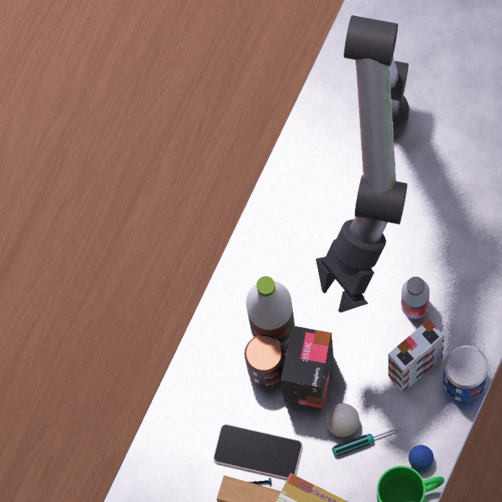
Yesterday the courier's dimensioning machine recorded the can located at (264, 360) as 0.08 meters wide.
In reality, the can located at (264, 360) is 0.08 meters wide.
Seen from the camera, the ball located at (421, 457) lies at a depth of 5.77 meters.
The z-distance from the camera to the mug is 5.8 meters.
